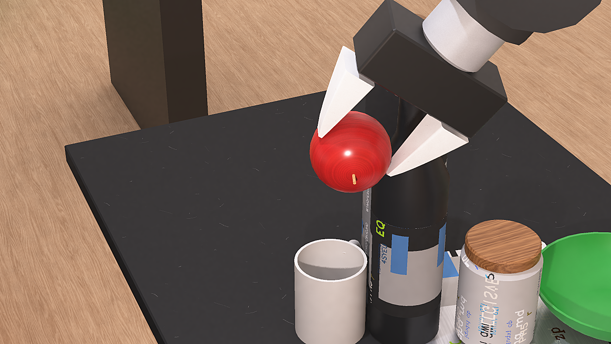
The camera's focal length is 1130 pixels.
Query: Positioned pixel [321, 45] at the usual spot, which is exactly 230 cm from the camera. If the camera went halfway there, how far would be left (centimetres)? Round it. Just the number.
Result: 115
